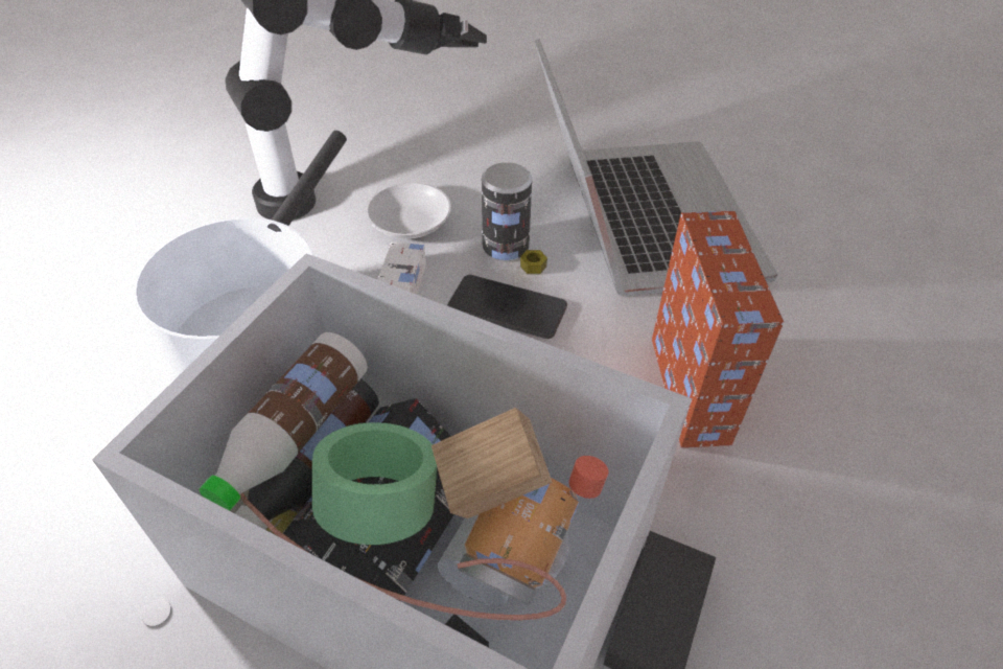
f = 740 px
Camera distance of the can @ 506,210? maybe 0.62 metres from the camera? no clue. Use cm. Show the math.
Real span ~ 6.3 cm
Edge pixels: (482, 211), (530, 211)
Apparent span = 530 - 482 = 48 px
Distance from the camera = focal length * real span / apparent span = 740 * 6.3 / 48 = 97.1 cm
